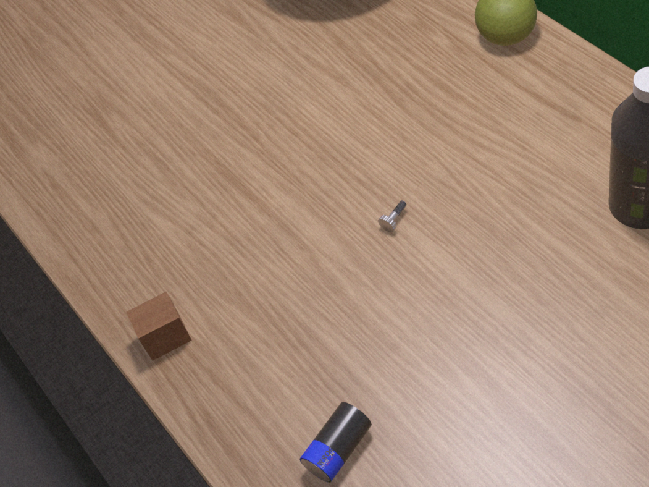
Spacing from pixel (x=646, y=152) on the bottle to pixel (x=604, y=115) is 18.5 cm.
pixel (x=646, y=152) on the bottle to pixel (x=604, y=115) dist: 18.5 cm
